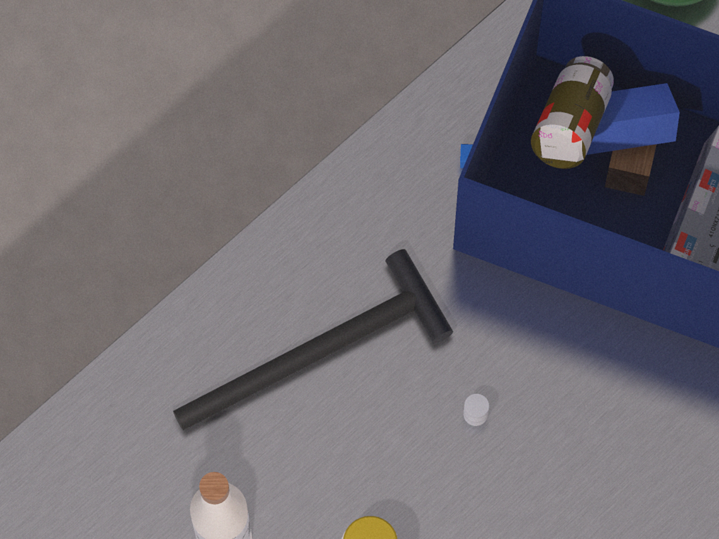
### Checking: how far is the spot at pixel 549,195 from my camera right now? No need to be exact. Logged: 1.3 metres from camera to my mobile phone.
3.3 metres

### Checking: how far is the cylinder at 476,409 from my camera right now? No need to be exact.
3.2 metres

